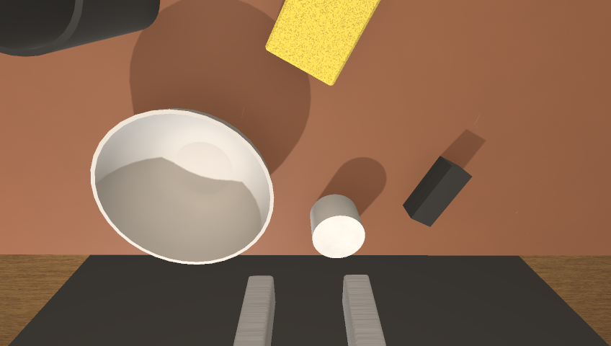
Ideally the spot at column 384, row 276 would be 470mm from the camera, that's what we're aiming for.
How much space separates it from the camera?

658mm

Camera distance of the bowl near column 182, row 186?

285mm

